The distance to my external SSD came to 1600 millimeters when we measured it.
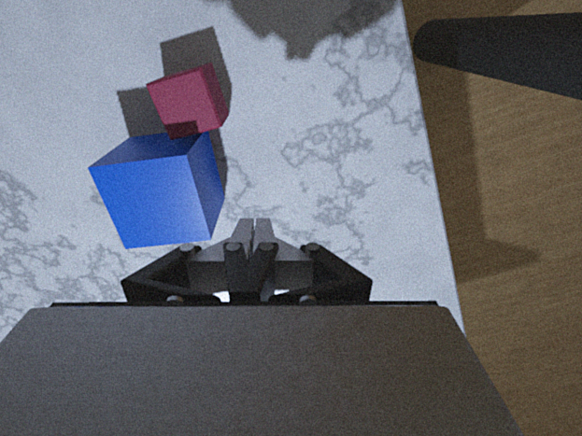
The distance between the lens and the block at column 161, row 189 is 184 millimeters.
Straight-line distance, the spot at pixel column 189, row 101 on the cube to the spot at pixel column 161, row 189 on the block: 53 millimeters.
